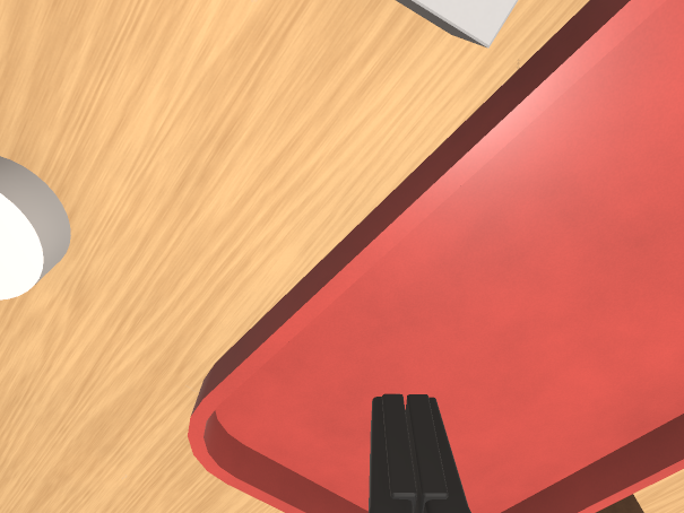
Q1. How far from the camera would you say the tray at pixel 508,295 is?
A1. 18.5 centimetres.

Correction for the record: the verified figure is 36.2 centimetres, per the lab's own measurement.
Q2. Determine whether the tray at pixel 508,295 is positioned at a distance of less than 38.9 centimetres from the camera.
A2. Yes.

